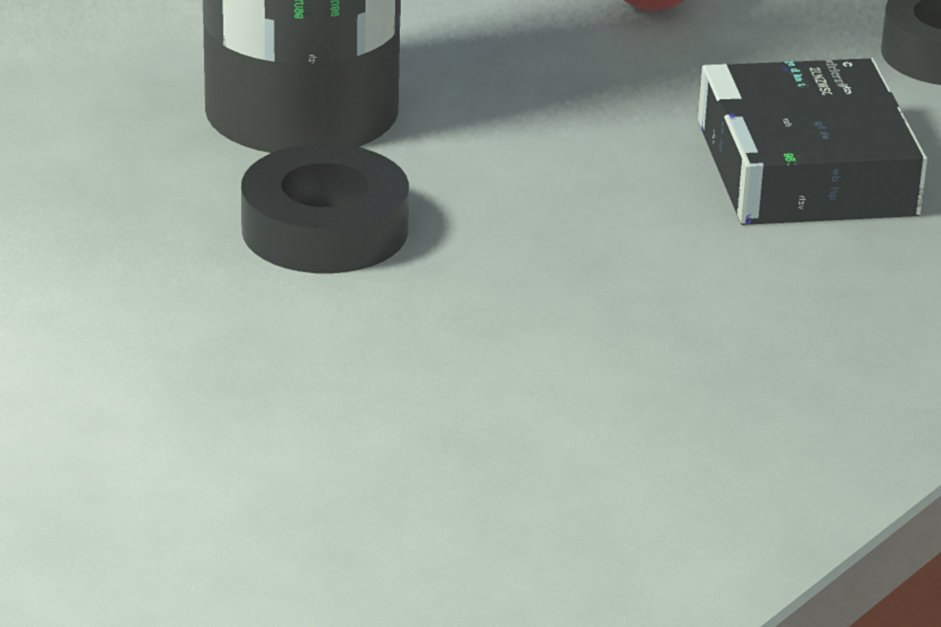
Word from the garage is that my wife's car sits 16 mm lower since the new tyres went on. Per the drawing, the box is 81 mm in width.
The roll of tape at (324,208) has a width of 60 mm.
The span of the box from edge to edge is 81 mm.
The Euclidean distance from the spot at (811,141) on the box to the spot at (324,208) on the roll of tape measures 185 mm.
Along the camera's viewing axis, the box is 1140 mm out.
